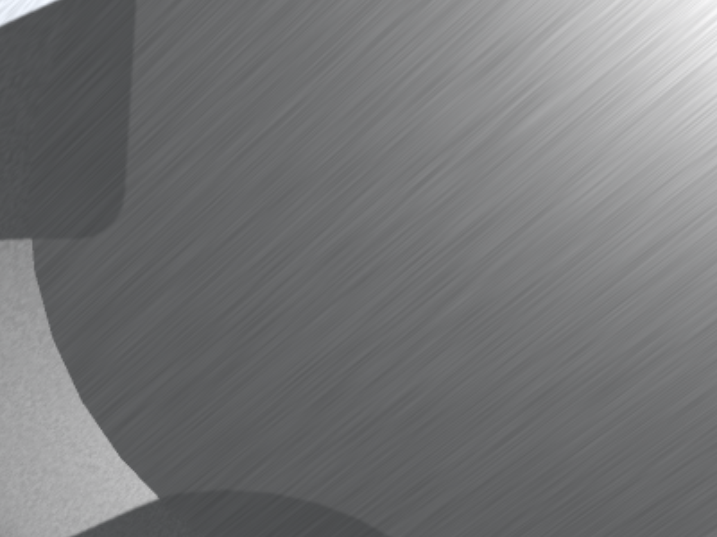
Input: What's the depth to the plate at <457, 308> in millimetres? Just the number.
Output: 121
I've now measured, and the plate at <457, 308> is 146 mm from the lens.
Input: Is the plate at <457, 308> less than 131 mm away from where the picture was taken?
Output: No
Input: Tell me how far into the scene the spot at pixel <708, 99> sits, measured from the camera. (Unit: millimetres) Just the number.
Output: 133
